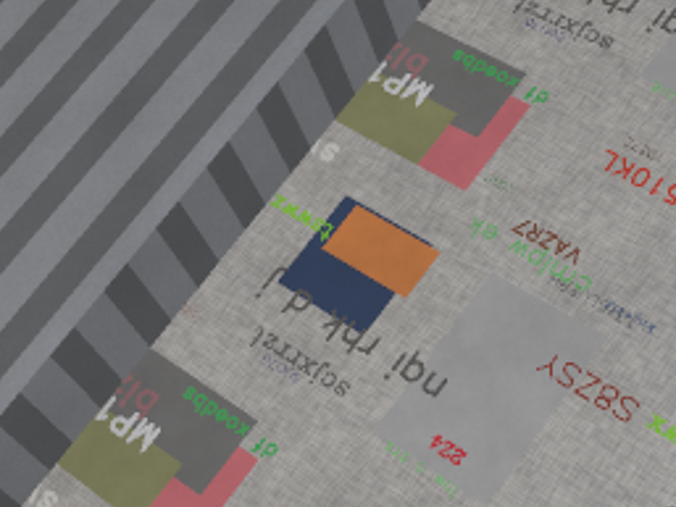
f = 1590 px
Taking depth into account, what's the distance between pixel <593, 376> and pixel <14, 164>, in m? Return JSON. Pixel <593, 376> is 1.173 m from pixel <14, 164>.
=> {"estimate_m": 1.173}
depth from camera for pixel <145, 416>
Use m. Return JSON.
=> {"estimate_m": 1.6}
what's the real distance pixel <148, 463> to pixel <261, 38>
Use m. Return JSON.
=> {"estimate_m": 1.232}
